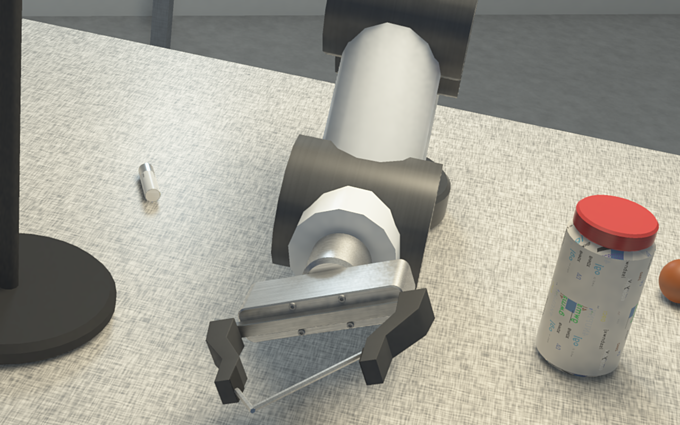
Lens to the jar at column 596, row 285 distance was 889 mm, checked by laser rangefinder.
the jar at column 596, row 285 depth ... 889 mm
